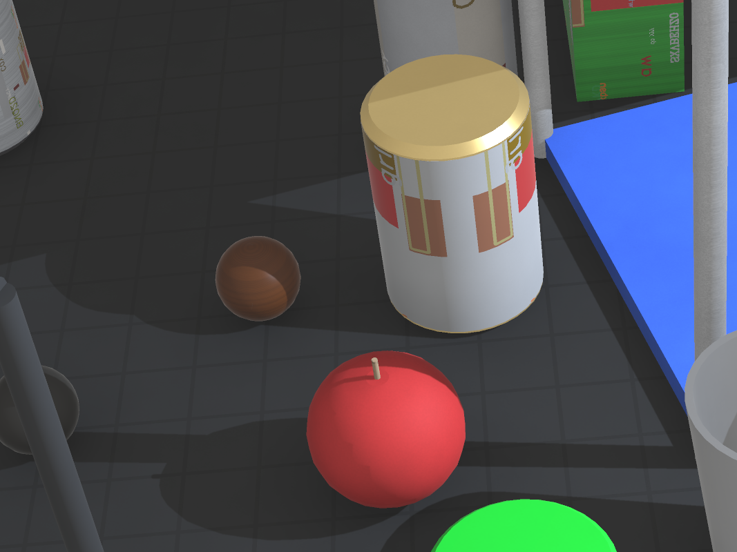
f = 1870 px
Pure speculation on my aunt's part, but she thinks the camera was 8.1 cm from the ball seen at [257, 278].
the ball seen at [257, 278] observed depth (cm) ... 85.5
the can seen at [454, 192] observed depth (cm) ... 79.8
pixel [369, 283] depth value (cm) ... 89.3
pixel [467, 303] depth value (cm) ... 84.2
